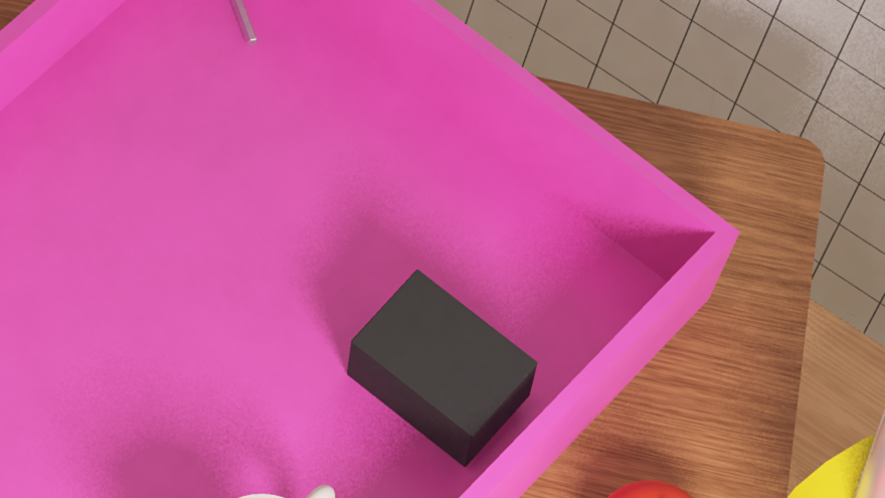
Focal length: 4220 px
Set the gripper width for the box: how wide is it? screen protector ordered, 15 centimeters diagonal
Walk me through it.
Depth ≈ 243.3 cm
Edges: (375, 315), (507, 420)
Size in the image = √((507 − 375)² + (420 − 315)²) = 169 px
Real size = depth × size in the image / focal length = 243.3 × 169 / 4220 = 9.7 cm
